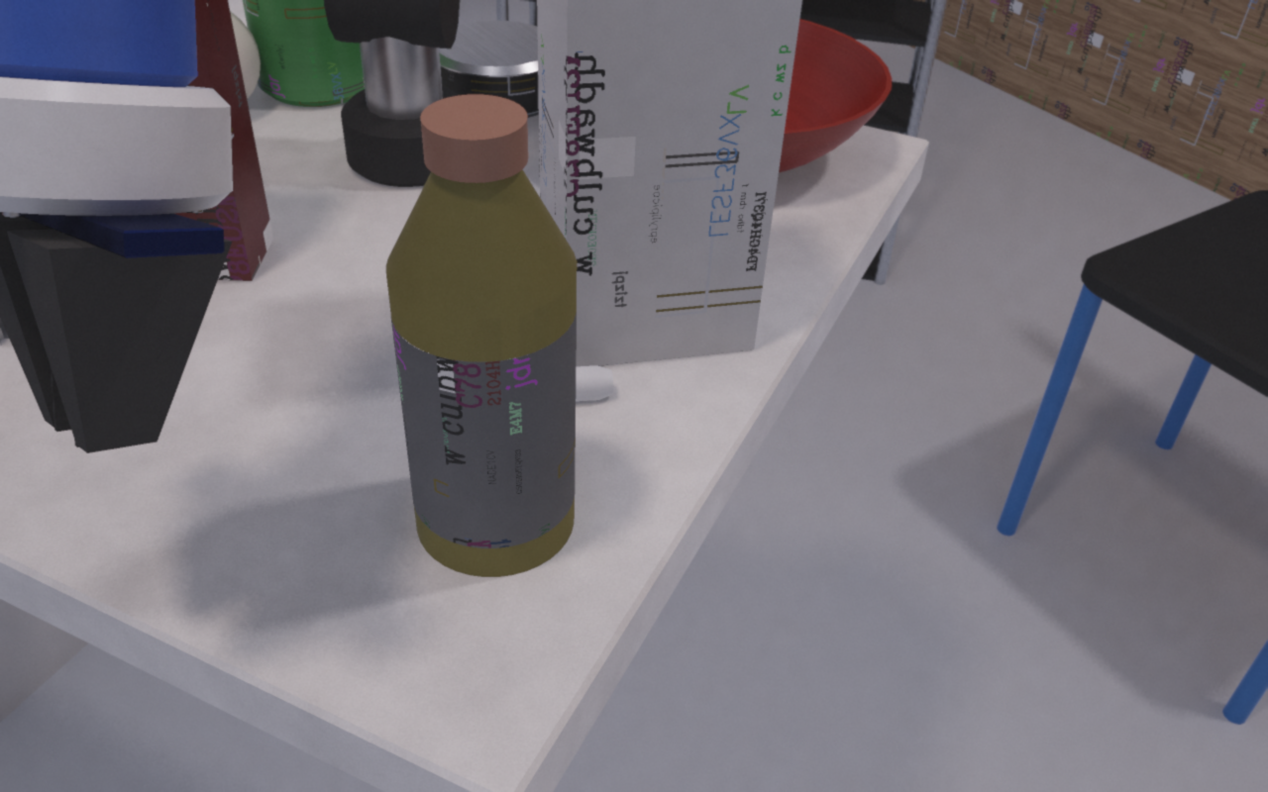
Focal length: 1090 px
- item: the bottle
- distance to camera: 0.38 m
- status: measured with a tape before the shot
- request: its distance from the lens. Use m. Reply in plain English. In camera coordinates, the bottle has a depth of 0.38 m.
